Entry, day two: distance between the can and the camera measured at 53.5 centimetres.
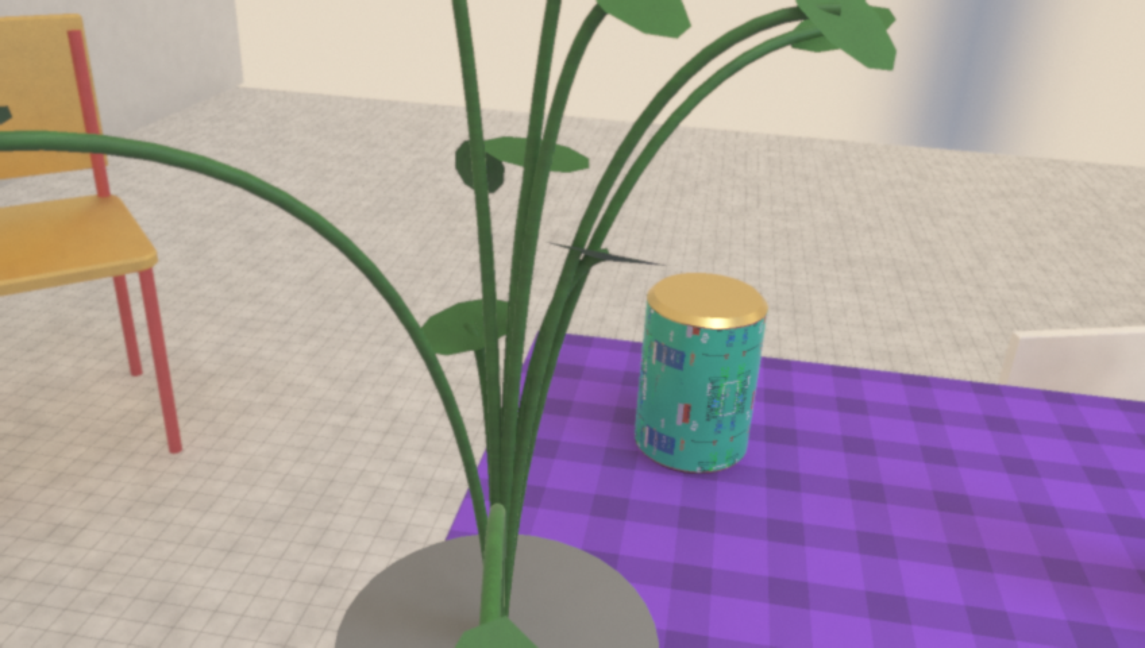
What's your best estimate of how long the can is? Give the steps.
Distance = 53.5 cm (from the question)
Endpoints: (688, 473), (710, 274)
Size in pixels = √((710 − 688)² + (473 − 274)²) = 200 px
Focal length ≈ 960 px
True size = distance × size in pixels / focal length = 53.5 × 200 / 960 = 11.1 cm
